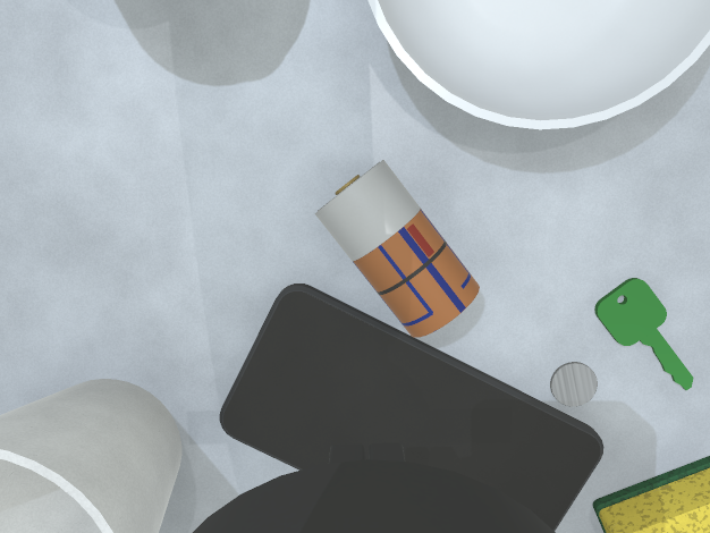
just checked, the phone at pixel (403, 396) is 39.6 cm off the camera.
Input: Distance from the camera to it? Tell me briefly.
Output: From what you told me, 39.6 cm.
